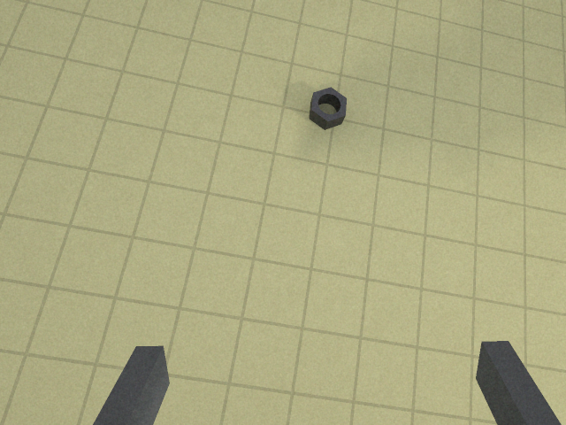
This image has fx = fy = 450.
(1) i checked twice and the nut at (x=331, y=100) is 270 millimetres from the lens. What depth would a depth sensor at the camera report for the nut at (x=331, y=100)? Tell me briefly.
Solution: 270 millimetres.
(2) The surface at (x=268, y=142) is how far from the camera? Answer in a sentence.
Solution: It's 263 millimetres away.
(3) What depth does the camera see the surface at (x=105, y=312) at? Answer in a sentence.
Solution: That's 226 millimetres.
